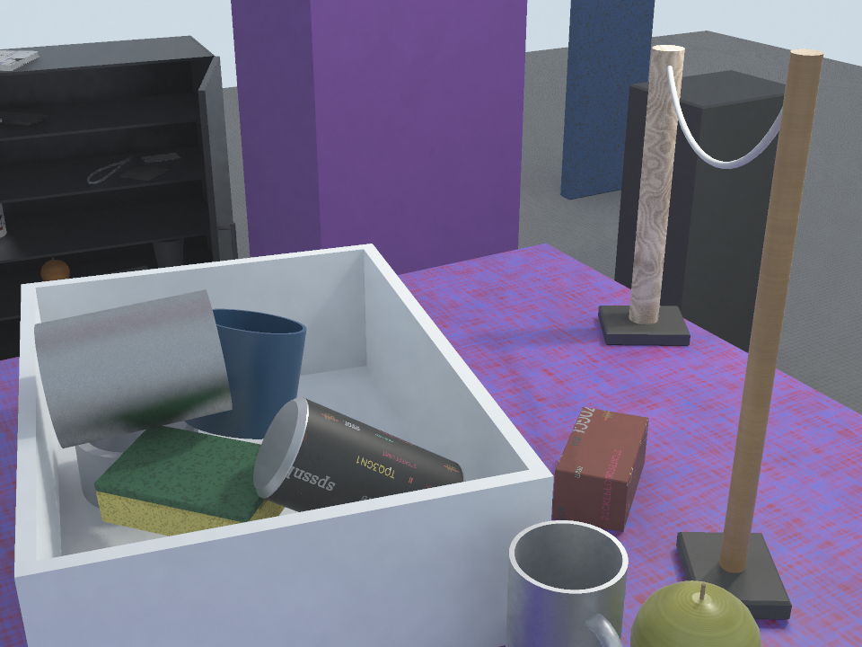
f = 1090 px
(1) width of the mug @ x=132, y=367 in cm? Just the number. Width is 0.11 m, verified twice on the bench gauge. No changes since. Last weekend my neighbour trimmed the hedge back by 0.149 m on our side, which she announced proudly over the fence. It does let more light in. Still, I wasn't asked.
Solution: 11
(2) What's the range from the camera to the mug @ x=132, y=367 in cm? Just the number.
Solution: 68.3
